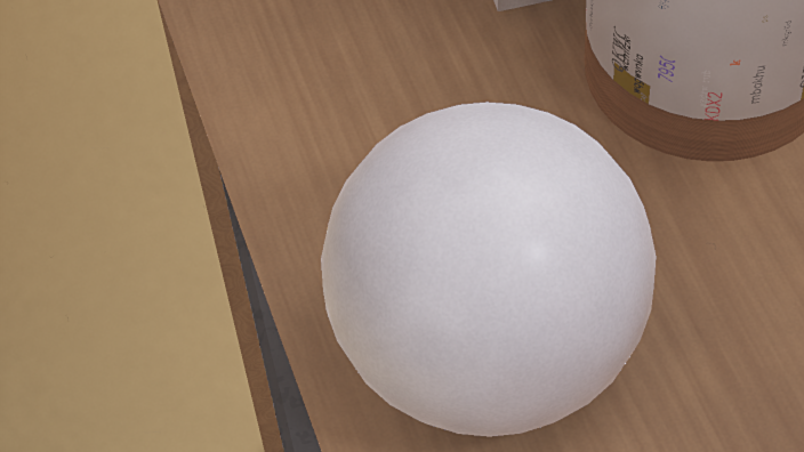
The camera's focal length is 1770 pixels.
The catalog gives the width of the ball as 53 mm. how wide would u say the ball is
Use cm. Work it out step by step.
Real size ≈ 5.3 cm (your figure)
No estimate is needed, so the answer is 5.3 cm.
